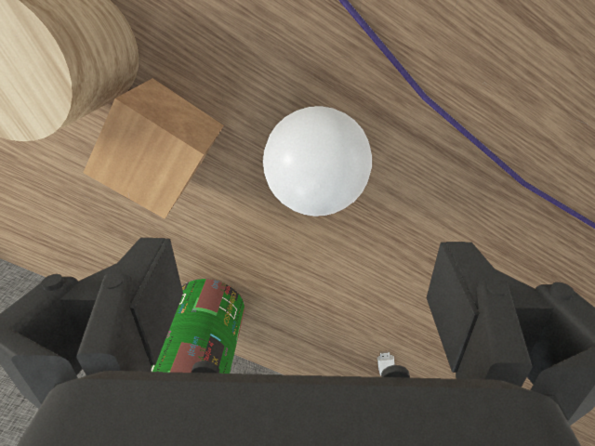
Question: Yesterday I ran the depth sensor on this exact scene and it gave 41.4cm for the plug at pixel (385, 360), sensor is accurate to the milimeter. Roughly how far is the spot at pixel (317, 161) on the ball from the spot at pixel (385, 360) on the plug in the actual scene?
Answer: 27.7cm

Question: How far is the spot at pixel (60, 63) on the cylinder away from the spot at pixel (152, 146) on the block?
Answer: 6.4cm

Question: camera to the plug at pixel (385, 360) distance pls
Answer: 41.4cm

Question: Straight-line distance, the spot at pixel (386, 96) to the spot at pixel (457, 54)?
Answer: 5.3cm

